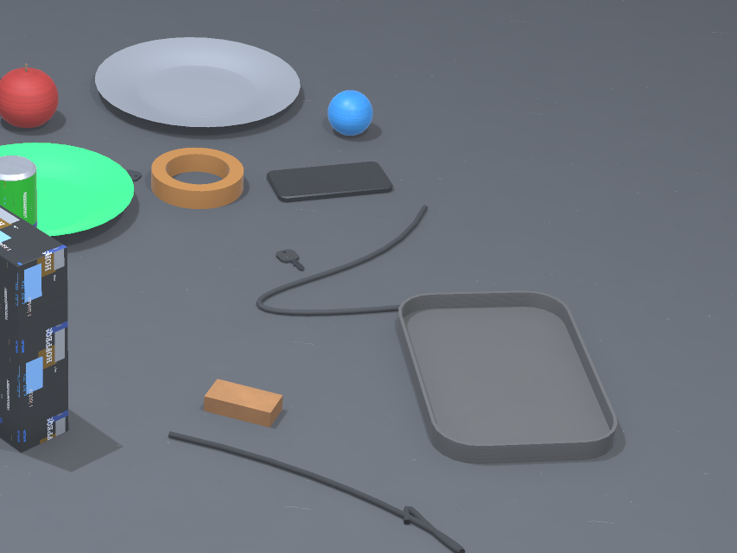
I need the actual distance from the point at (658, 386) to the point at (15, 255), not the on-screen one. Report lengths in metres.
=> 0.7 m.
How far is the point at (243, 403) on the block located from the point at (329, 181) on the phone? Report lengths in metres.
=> 0.5 m.
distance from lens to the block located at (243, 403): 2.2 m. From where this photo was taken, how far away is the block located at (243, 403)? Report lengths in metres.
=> 2.2 m.
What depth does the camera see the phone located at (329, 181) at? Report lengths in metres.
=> 2.64 m.
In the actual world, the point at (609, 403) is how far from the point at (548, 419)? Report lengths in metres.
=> 0.07 m.
